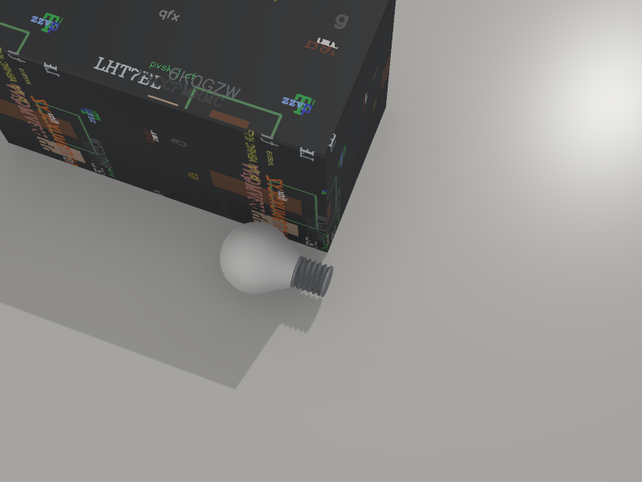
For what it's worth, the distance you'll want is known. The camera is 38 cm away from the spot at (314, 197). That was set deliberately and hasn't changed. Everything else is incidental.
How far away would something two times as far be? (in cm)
76 centimeters.
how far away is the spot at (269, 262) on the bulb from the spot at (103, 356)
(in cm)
7.8 centimeters.
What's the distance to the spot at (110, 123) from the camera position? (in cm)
38.7 centimeters.
